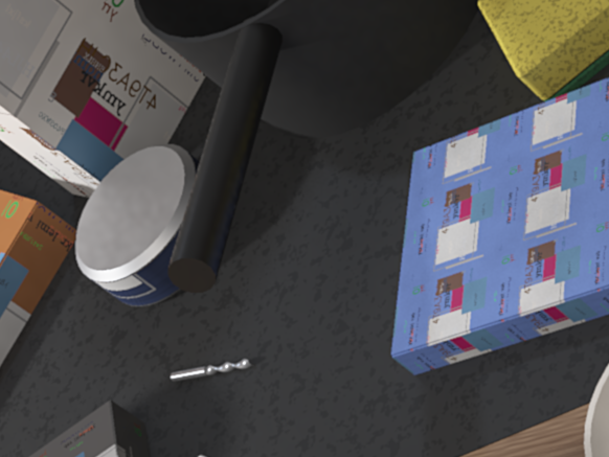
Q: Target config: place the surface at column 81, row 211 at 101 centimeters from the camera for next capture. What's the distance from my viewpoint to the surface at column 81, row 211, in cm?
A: 135.9
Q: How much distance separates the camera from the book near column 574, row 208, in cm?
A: 106.9
